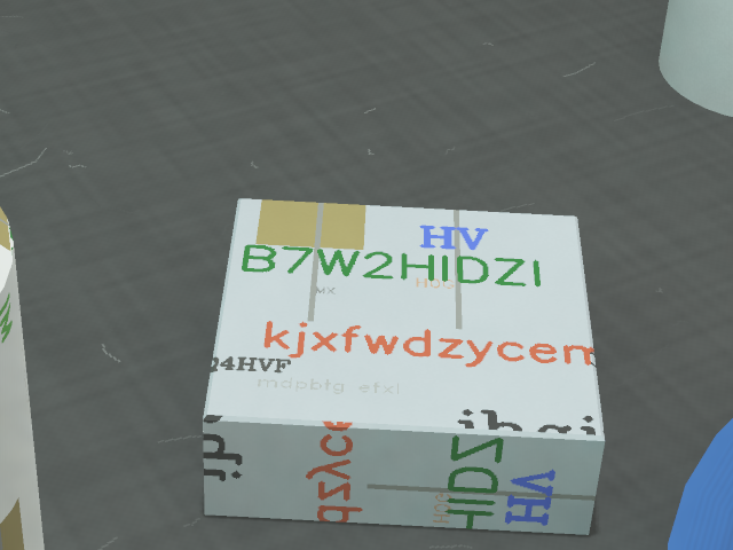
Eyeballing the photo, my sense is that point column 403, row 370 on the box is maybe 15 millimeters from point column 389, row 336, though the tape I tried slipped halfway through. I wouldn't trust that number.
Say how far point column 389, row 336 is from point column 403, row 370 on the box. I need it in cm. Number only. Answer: 1.2
